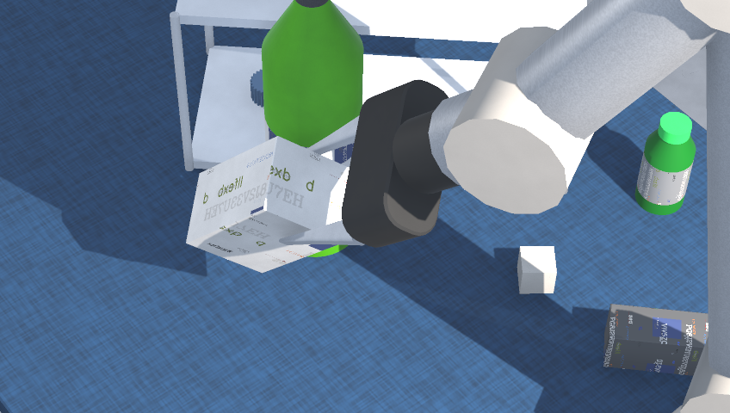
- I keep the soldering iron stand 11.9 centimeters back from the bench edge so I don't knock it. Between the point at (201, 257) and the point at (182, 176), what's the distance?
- about 10.5 centimeters
